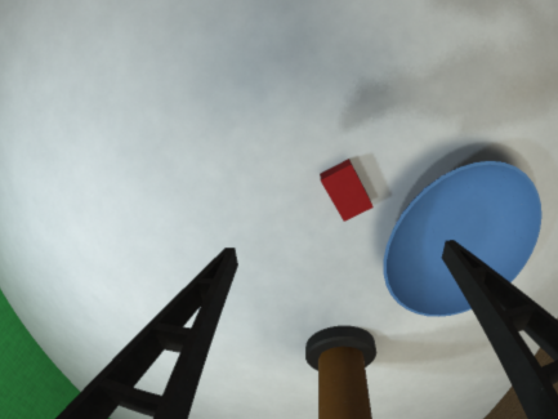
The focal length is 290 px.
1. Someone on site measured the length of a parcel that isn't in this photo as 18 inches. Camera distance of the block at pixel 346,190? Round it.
The block at pixel 346,190 sits about 9 inches away.
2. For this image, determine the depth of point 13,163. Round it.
Close to 11 inches.
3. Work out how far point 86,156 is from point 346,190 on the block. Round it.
About 11 inches, straight-line.
